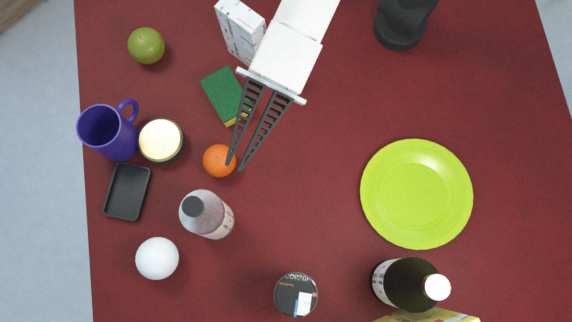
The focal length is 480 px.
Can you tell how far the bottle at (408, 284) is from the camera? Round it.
63 cm
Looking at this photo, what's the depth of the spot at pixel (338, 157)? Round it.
90 cm
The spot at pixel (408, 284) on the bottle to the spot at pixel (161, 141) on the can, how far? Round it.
51 cm
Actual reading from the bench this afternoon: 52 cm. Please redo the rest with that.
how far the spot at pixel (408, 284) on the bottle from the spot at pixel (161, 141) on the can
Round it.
52 cm
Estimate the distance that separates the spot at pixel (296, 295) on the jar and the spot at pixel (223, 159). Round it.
28 cm
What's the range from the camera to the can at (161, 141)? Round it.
91 cm
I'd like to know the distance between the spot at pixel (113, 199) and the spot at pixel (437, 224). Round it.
61 cm
